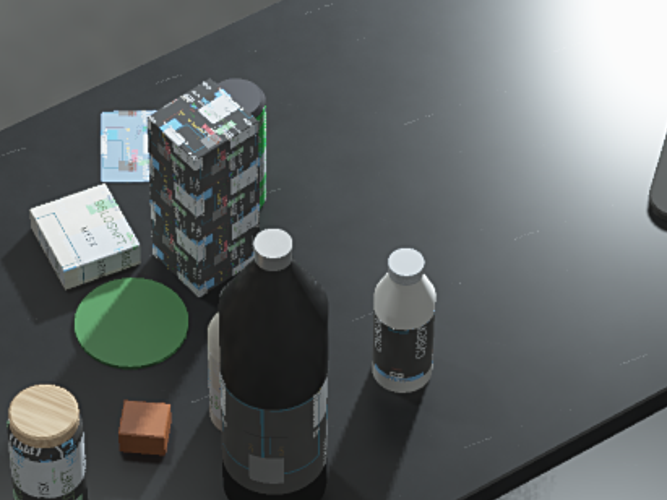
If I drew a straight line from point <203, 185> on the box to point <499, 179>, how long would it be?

0.33 m

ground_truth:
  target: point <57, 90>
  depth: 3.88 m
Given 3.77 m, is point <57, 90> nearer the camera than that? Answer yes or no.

no

